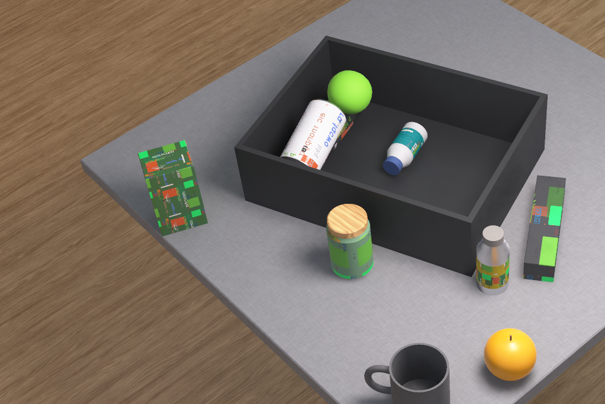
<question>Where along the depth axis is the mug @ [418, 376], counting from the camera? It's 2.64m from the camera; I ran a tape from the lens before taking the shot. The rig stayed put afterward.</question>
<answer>2.64m</answer>
